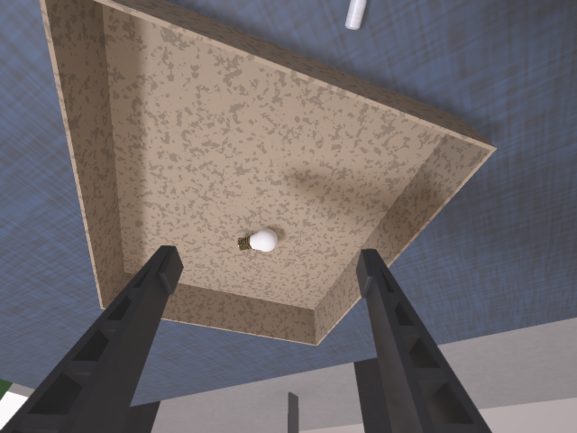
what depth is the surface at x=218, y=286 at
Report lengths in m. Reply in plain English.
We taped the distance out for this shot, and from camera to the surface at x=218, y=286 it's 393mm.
The surface at x=218, y=286 is at a depth of 0.393 m.
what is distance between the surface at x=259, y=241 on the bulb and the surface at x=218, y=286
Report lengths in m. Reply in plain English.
The surface at x=259, y=241 on the bulb and the surface at x=218, y=286 are 0.136 m apart.
